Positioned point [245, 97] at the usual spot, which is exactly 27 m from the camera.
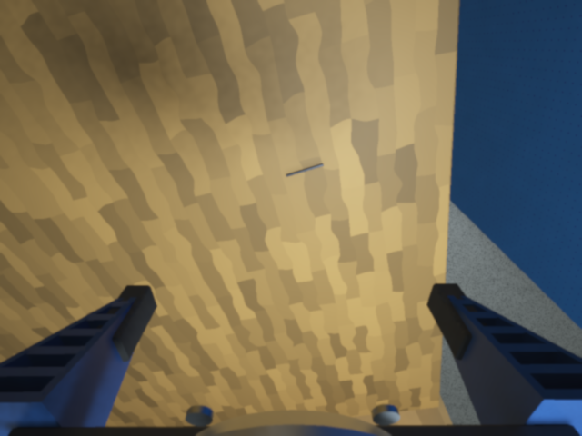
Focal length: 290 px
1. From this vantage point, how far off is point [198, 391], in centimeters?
53.1 centimetres
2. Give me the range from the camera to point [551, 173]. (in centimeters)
62.6 centimetres
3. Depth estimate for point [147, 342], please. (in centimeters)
45.5 centimetres
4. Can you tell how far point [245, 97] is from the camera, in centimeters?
Roughly 26.6 centimetres. The 27 m figure must have the wrong number or unit.
